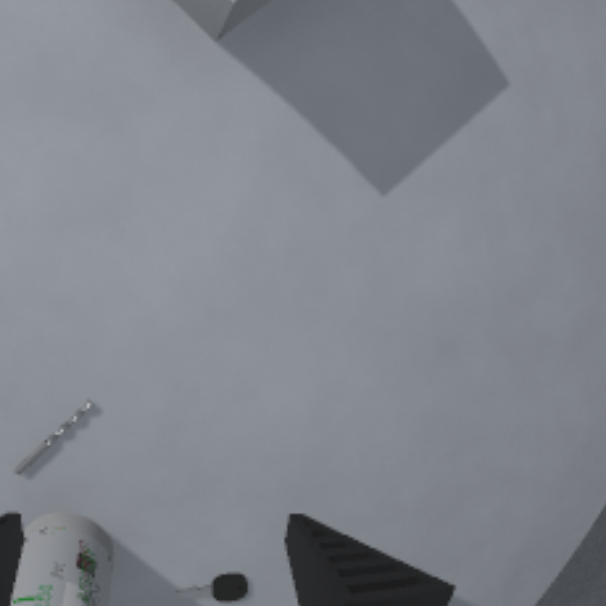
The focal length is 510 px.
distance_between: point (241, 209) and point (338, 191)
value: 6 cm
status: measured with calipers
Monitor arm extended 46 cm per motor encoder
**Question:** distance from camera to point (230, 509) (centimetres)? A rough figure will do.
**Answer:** approx. 33 cm

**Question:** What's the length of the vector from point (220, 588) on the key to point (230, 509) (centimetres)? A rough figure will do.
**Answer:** approx. 7 cm

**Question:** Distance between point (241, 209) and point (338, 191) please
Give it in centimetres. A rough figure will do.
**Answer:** 6 cm

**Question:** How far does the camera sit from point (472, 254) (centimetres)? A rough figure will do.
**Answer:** approx. 34 cm

